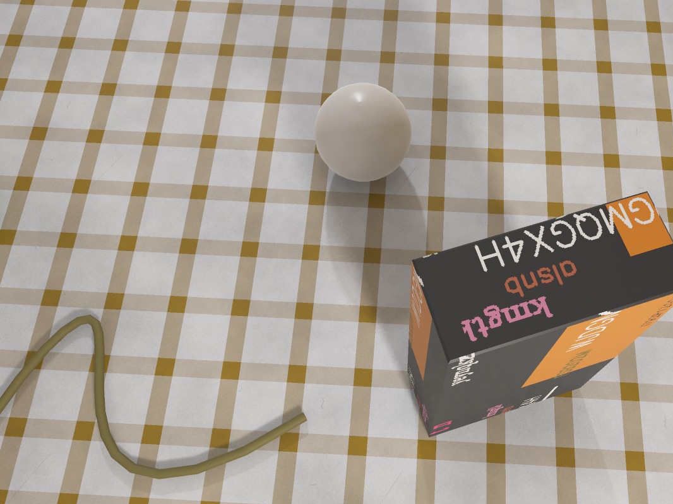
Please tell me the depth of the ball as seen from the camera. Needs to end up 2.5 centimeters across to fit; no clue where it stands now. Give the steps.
Actual size ≈ 5.5 cm
Edges: (314, 132), (411, 132)
Apparent size = 411 − 314 = 97 px
Focal length ≈ 680 px
Depth = focal length × actual size / apparent size = 680 × 5.5 / 97 = 38.6 cm
